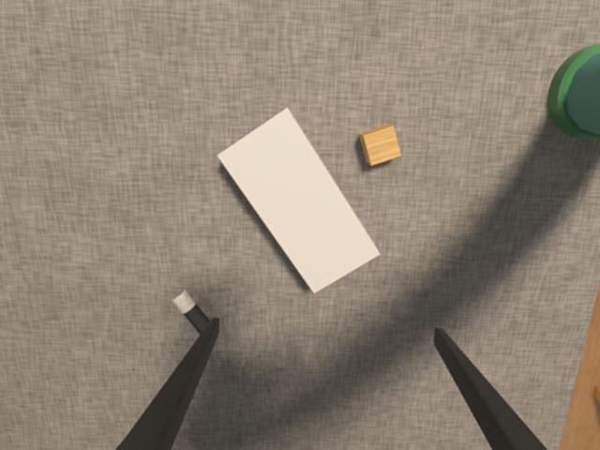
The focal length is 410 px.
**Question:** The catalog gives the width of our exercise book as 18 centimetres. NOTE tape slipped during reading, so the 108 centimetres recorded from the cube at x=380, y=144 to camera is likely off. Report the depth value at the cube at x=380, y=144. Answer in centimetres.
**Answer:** Approximately 39 centimetres

